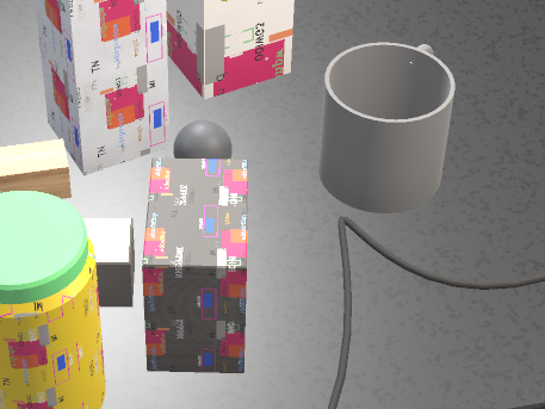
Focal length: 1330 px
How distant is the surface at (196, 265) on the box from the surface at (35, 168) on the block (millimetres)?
208

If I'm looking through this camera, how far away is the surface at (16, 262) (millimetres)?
715

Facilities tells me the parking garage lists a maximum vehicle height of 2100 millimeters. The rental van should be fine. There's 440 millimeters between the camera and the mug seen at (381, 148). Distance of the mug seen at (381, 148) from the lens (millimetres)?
440

